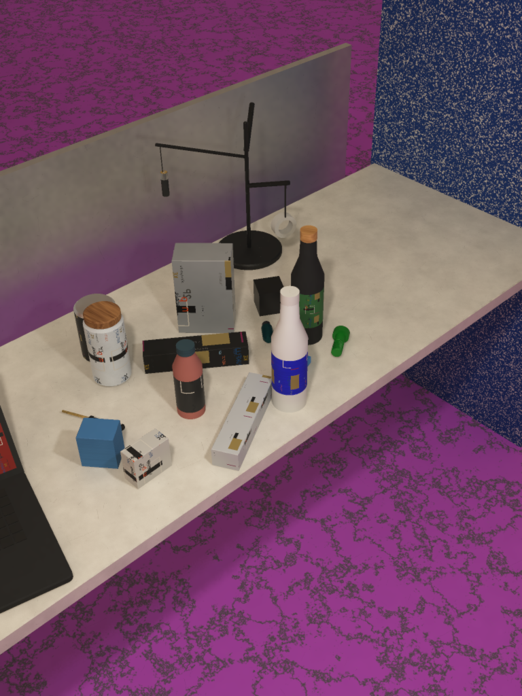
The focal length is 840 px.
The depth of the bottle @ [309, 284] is 1.48 m.
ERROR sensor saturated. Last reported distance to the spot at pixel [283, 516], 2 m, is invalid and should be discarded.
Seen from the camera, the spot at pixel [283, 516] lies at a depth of 2.02 m.
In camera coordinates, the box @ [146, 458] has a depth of 1.28 m.
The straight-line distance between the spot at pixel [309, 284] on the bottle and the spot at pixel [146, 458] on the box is 0.43 m.
